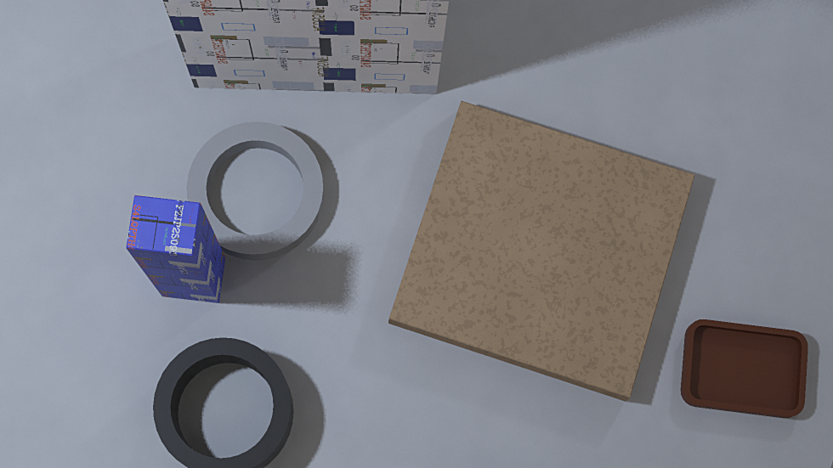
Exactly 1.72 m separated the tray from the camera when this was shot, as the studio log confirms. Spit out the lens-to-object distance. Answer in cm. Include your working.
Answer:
Distance from the camera: about 172.0 cm (given)
Answer: 172.0 cm
